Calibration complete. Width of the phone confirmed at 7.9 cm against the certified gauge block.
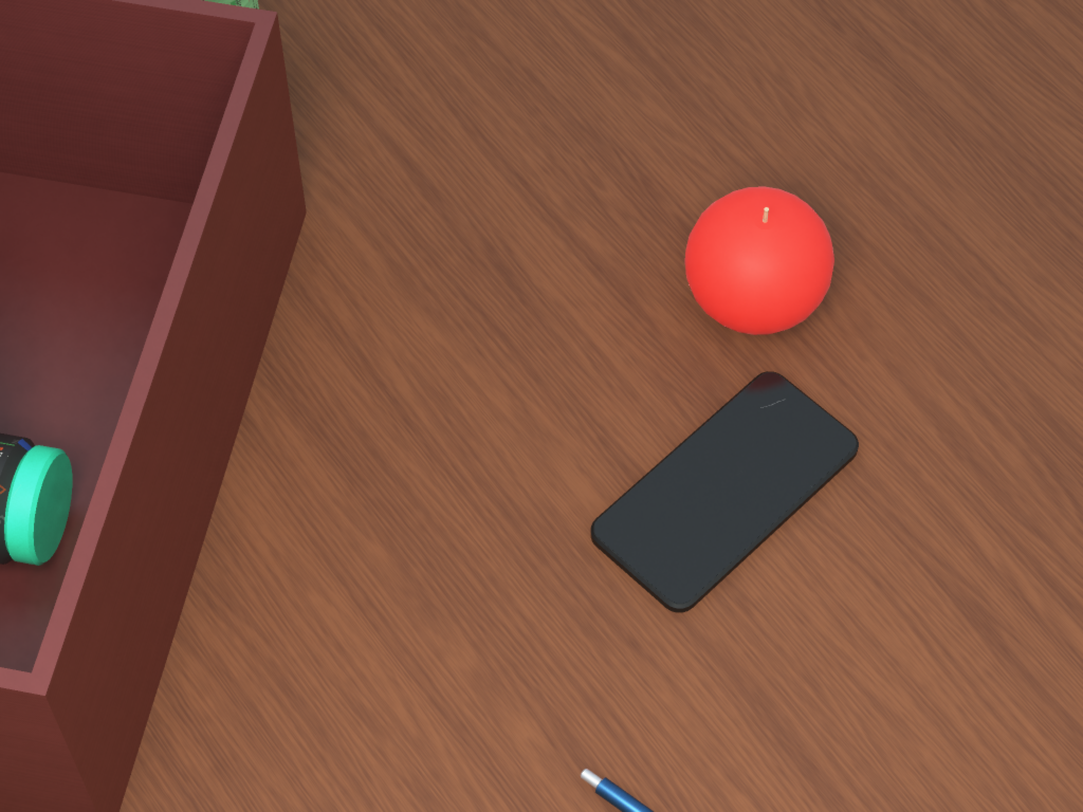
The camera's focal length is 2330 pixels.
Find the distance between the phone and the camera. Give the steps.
Physical size = 7.9 cm, as given
Opposite edges: (681, 443), (768, 537)
Size in the image = sqrt((768 - 681)**2 + (537 - 443)**2) = 128 px
Depth = focal length * physical size / size in the image = 2330 * 7.9 / 128 = 143.8 cm
